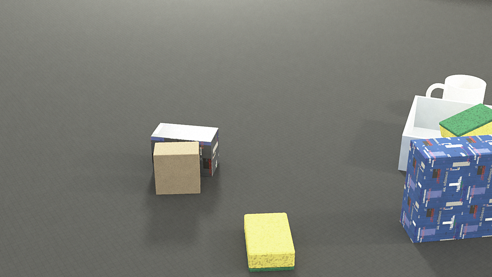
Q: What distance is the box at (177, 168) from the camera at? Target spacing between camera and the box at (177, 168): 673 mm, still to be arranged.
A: Looks like 1139 mm.
